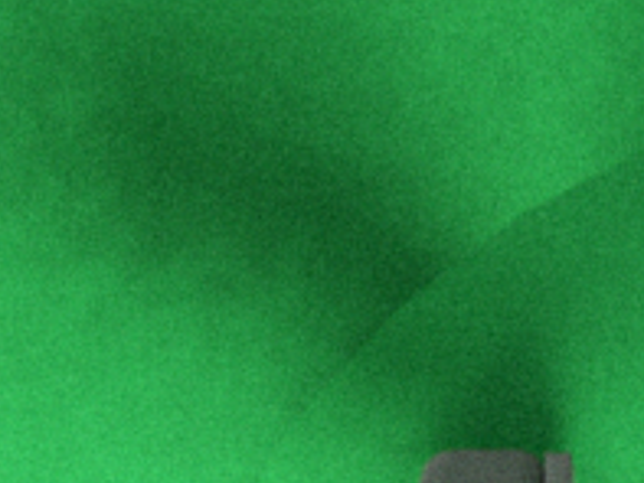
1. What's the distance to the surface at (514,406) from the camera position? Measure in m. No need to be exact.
0.1 meters
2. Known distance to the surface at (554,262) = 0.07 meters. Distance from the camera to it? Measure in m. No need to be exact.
0.07 meters
